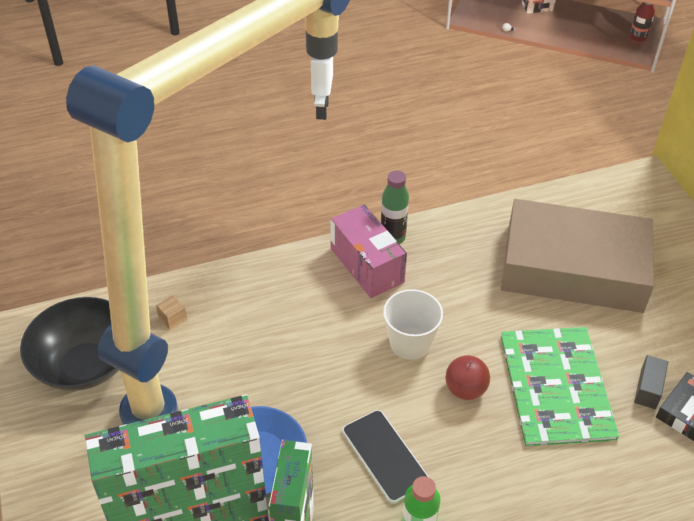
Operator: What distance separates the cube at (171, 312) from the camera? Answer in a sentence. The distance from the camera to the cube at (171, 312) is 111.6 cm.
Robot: The depth is 111.6 cm.
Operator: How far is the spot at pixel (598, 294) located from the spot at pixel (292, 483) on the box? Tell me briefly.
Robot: Straight line: 47.9 cm.
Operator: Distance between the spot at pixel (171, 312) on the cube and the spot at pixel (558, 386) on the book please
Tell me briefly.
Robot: 44.8 cm
